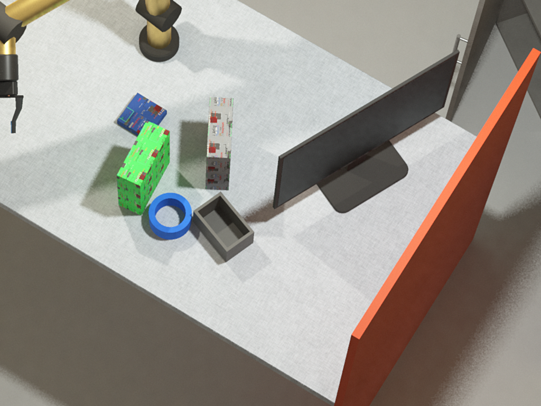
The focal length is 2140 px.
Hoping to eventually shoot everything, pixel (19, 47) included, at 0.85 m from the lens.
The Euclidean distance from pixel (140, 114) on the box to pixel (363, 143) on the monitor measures 0.58 m.
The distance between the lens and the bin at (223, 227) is 5.28 m.
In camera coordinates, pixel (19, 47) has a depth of 5.44 m.
